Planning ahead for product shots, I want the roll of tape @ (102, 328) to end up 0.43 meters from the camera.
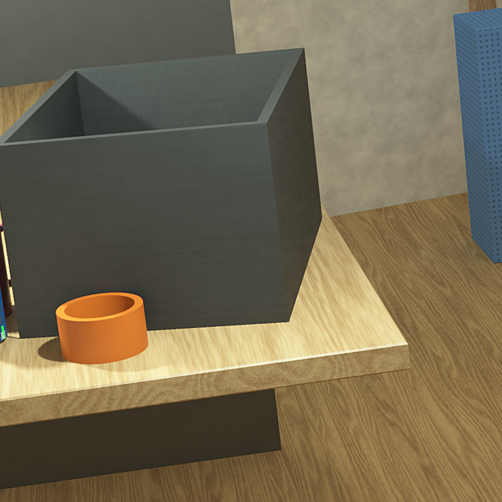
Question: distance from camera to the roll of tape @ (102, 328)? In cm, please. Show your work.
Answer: Physical size ≈ 9.1 cm
Endpoints: (59, 334), (145, 322)
Apparent size = √((145 − 59)² + (334 − 322)²) = 87 px
Focal length ≈ 1960 px
Depth = focal length × physical size ÷ apparent size = 1960 × 9.1 ÷ 87 = 205.0 cm
